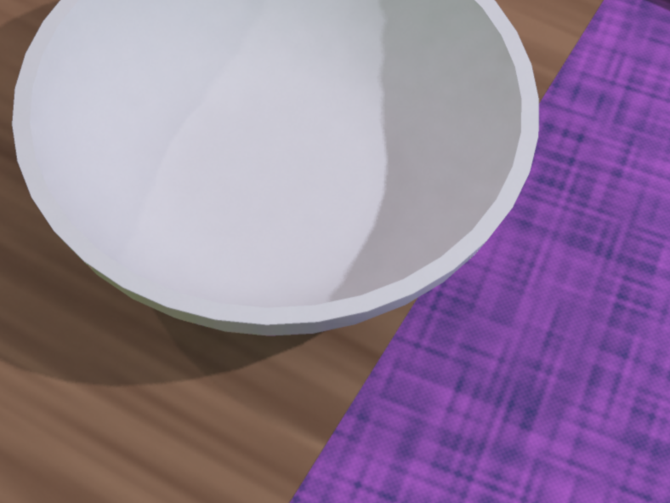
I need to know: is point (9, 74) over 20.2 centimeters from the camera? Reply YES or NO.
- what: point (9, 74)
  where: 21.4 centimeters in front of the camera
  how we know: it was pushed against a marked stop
YES.
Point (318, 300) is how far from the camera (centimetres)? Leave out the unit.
18.4
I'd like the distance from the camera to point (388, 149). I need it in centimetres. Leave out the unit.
20.3
